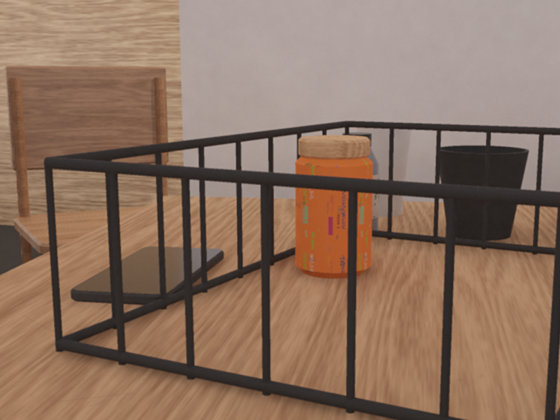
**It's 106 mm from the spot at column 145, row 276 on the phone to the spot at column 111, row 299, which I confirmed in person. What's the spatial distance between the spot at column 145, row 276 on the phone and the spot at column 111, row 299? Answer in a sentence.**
A straight line from the spot at column 145, row 276 on the phone to the spot at column 111, row 299 would be 106 mm long.

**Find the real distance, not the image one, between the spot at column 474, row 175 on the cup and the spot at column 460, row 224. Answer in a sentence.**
The segment joining the spot at column 474, row 175 on the cup and the spot at column 460, row 224 has a length of 53 mm.

